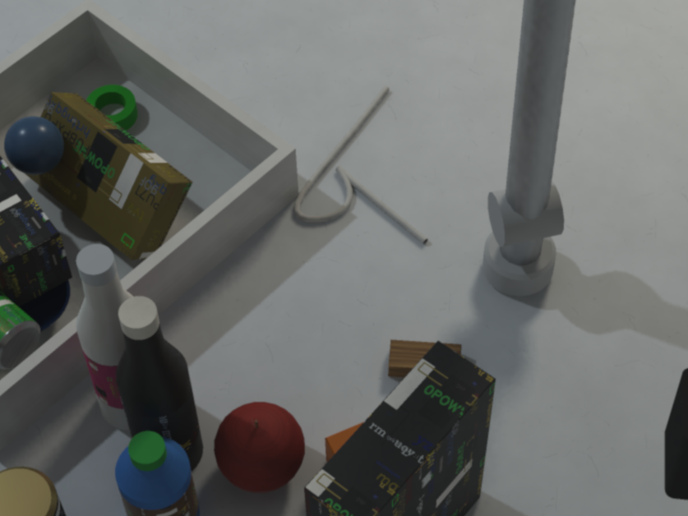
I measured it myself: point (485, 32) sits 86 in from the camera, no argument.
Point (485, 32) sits 86 in from the camera.
